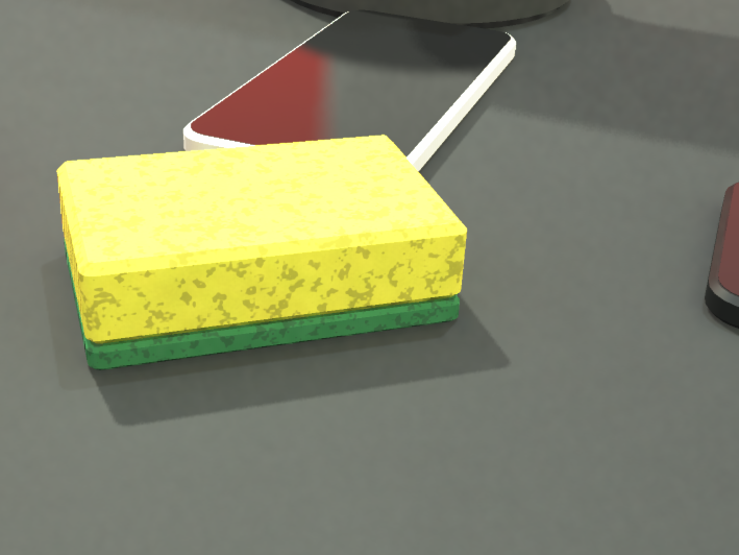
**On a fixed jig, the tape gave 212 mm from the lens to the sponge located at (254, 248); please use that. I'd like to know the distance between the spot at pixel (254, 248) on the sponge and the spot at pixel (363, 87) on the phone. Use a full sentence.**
Measured in 3D, the distance from the spot at pixel (254, 248) on the sponge to the spot at pixel (363, 87) on the phone is 133 mm.

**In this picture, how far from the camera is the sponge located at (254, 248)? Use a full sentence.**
The sponge located at (254, 248) is at a depth of 212 mm.

